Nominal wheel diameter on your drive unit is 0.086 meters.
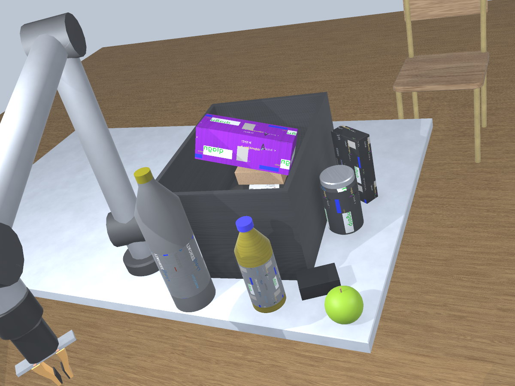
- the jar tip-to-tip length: 0.149 meters
